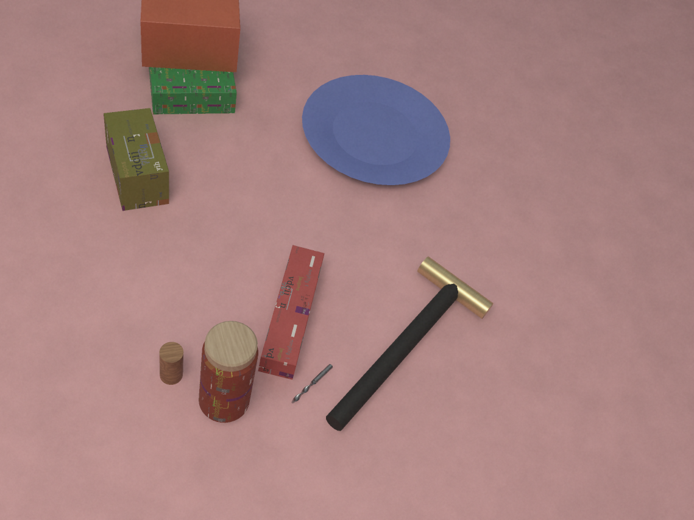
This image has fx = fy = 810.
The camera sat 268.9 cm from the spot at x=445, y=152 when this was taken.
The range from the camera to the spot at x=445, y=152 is 268.9 cm.
